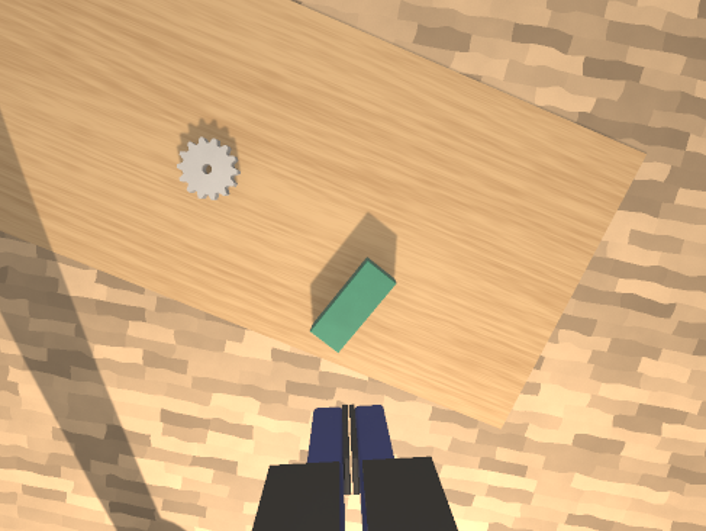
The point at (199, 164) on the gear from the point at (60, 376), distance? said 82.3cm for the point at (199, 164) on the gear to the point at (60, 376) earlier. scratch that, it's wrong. 23.7cm
